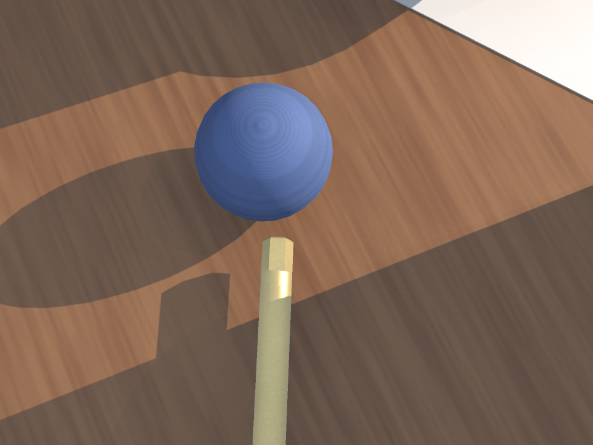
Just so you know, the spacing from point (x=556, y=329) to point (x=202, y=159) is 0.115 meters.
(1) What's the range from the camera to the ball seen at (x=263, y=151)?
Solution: About 0.218 meters.
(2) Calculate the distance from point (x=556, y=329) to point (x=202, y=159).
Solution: 0.115 meters.
